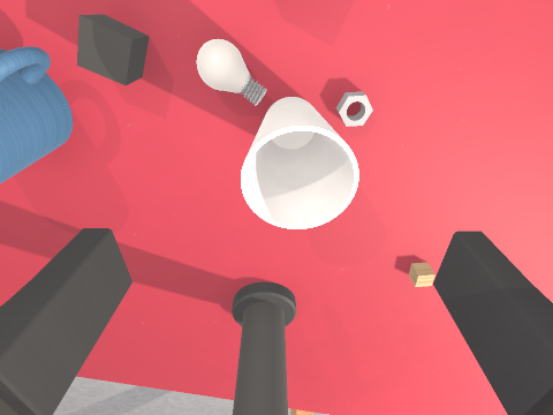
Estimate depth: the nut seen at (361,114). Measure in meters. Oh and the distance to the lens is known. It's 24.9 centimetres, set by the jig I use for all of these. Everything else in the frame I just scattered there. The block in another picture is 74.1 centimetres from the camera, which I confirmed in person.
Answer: 0.249m
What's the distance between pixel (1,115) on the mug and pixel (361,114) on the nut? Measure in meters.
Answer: 0.263m
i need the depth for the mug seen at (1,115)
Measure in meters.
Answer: 0.194m
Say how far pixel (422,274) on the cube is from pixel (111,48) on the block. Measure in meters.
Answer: 0.388m
